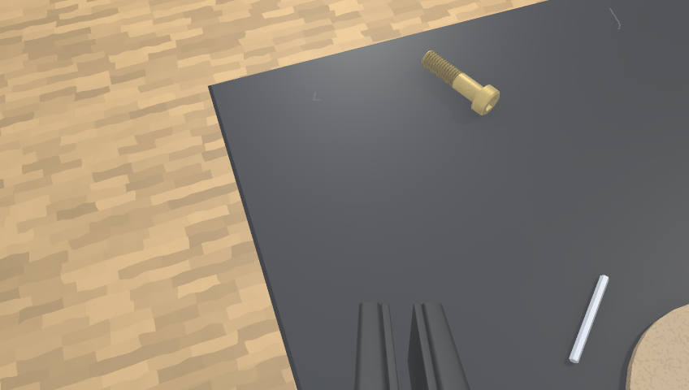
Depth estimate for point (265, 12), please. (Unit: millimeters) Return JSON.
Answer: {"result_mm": 1319}
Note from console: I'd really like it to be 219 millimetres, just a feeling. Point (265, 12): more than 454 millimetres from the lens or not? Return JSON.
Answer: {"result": true}
